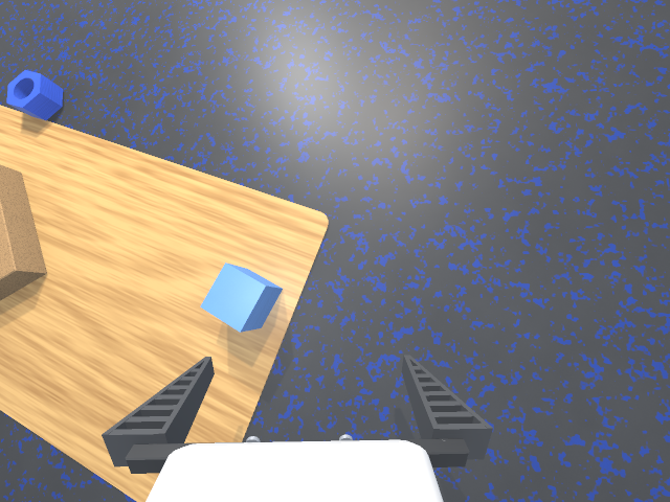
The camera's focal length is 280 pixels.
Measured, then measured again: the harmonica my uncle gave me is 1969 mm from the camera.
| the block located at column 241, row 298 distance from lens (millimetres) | 190 |
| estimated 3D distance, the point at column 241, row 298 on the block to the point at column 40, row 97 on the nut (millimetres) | 305 |
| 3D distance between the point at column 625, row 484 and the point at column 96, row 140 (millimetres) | 491 |
